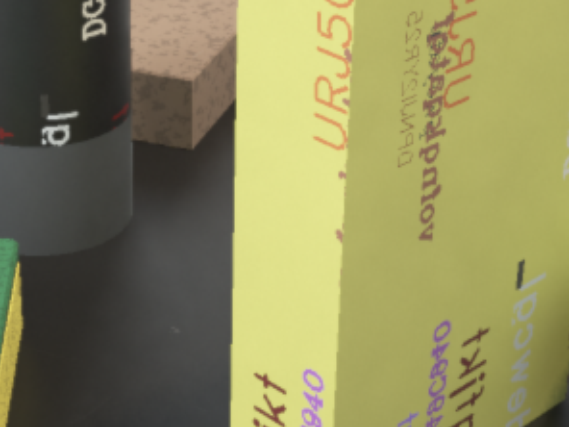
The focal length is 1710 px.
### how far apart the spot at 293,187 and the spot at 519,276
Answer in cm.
8.6

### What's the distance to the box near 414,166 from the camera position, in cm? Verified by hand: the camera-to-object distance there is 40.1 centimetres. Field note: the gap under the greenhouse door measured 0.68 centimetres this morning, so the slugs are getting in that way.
40.1

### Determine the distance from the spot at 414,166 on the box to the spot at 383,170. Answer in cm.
1.1

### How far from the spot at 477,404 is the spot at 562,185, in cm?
6.3

